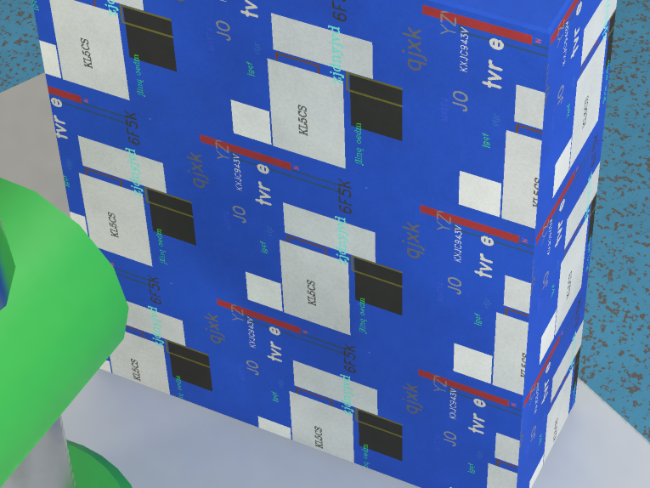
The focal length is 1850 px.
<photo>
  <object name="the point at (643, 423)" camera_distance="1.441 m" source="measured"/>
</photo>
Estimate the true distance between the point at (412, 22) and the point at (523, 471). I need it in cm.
17.8 cm

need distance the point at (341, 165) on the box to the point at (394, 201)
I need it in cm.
1.8 cm

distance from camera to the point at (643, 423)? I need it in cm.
144.1 cm

